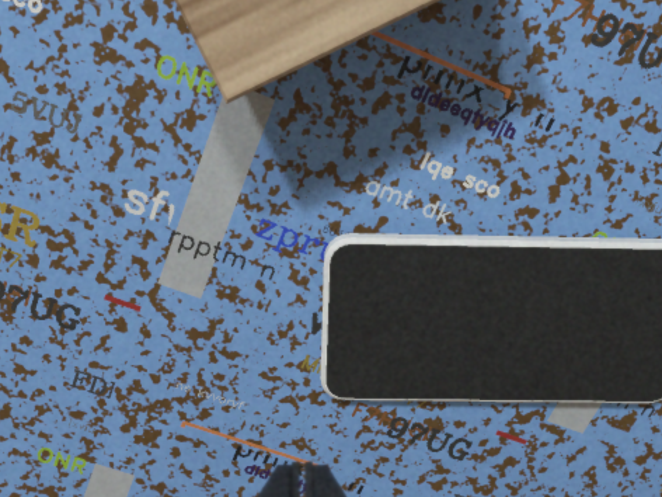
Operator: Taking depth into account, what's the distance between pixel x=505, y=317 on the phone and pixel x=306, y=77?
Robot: 116 millimetres
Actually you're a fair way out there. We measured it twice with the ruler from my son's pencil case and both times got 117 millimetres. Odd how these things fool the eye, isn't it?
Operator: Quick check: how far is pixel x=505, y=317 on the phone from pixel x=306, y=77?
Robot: 117 millimetres
